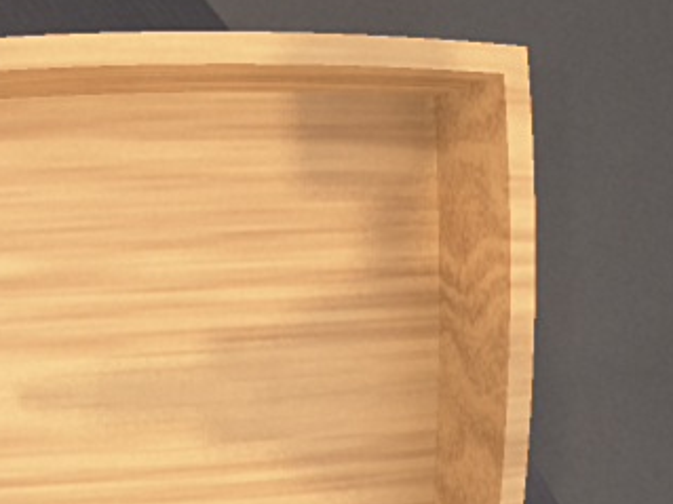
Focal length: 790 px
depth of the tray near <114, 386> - 19.5cm
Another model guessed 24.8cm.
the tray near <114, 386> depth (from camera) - 19.5cm
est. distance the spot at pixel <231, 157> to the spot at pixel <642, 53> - 14.6cm
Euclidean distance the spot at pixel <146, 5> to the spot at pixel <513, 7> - 11cm
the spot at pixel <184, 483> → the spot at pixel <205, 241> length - 6.5cm
